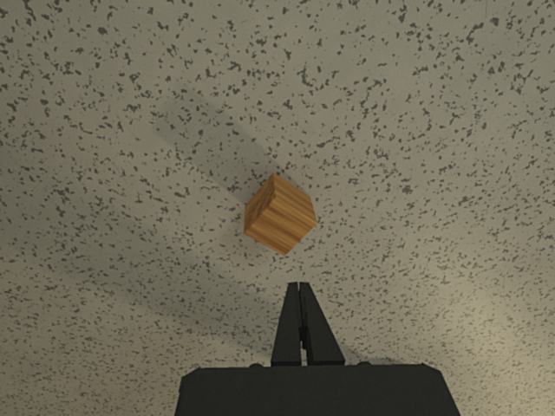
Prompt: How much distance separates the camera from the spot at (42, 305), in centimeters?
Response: 26.6 cm.

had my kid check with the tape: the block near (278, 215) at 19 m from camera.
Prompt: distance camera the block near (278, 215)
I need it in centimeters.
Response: That 19 m doesn't fit this picture. I'd estimate 19 cm.

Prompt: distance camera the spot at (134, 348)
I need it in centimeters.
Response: 30.5 cm.

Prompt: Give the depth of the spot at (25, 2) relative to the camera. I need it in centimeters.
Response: 15.4 cm.

